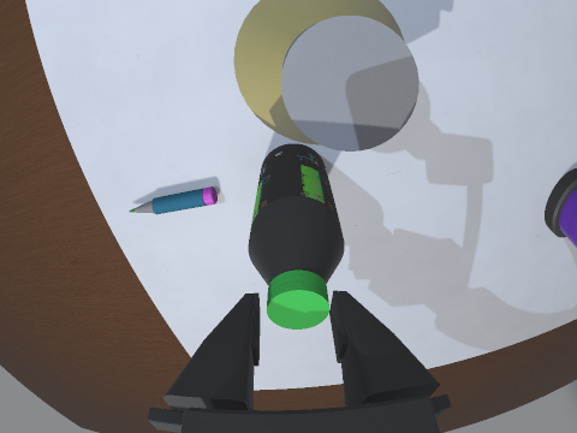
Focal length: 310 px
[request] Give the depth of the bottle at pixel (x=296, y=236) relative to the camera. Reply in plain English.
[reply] The distance from the camera to the bottle at pixel (x=296, y=236) is 0.157 m.
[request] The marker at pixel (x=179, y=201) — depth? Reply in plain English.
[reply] The depth of the marker at pixel (x=179, y=201) is 0.263 m.
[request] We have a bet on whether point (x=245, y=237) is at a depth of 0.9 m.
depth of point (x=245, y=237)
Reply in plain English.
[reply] In camera coordinates, point (x=245, y=237) has a depth of 0.304 m.
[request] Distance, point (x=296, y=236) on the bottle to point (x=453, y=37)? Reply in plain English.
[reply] Measured point to point, point (x=296, y=236) on the bottle and point (x=453, y=37) are 0.206 m apart.
